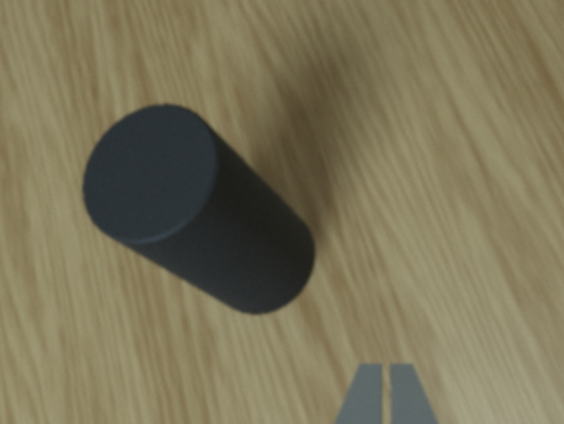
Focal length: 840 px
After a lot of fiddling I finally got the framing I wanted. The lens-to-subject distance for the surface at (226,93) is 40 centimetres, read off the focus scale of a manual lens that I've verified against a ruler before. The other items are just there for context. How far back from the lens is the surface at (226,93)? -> 40 centimetres
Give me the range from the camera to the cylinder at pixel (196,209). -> about 26.3 centimetres
